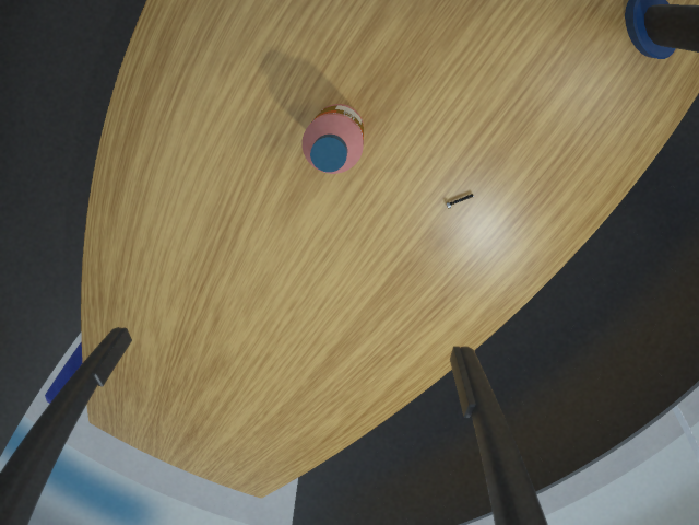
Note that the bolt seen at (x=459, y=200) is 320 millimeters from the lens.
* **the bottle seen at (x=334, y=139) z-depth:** 211 millimeters
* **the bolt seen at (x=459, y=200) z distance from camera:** 320 millimeters
